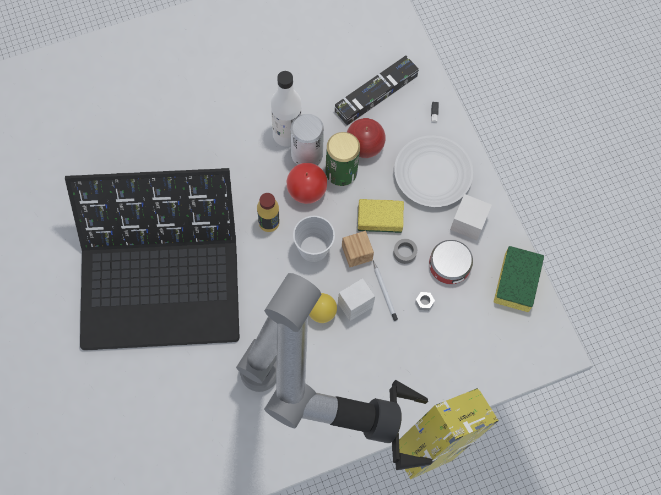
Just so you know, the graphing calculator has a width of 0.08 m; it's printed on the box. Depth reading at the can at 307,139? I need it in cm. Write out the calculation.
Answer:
True size ≈ 6.3 cm
Endpoints: (291, 139), (323, 139)
Size in pixels = 323 - 291 = 32 px
Focal length ≈ 1030 px
Depth = focal length * true size / size in pixels = 1030 * 6.3 / 32 = 202.8 cm
